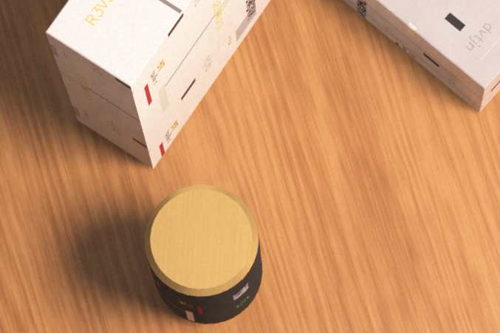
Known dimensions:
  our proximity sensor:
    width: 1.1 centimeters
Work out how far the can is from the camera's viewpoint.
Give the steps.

Real size: about 7.2 cm
Edge pixels: (149, 265), (259, 243)
Size in the image = sqrt((259 - 149)^2 + (265 - 243)^2) = 112 px
Focal length: about 2620 px
Depth = focal length * real size / size in the image = 2620 * 7.2 / 112 = 168.4 cm
